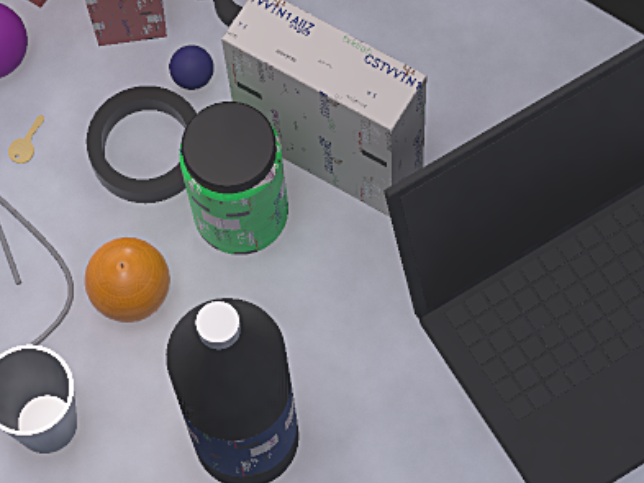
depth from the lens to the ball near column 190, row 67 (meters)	1.82
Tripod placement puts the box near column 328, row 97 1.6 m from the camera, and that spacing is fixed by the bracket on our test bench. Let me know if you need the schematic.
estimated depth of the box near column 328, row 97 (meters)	1.6
